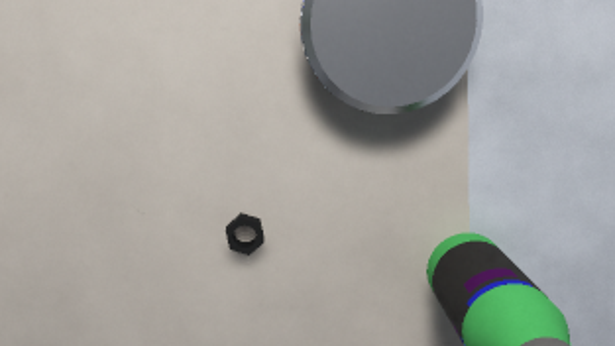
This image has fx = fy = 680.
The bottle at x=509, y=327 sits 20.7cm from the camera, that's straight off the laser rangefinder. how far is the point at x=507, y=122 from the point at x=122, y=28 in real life Taking depth into account, the point at x=122, y=28 and the point at x=507, y=122 are 15.3cm apart.
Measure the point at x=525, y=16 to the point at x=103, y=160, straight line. Between the point at x=525, y=16 and the point at x=103, y=160, the distance is 17.2cm.
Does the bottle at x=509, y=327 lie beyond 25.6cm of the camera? no
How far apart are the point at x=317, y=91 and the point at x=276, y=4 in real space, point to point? The direct distance between the point at x=317, y=91 and the point at x=276, y=4 works out to 3.6cm.
